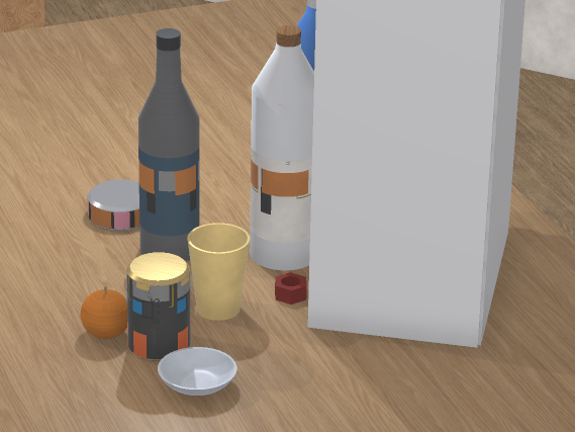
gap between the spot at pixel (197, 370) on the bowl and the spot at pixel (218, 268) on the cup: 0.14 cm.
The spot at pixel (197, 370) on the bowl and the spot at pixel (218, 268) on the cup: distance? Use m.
It looks closer to 0.14m, so I'd double-check that 0.14 cm.
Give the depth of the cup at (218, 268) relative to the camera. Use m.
2.73m or so.
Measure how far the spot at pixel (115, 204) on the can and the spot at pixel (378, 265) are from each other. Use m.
About 0.42m apart.
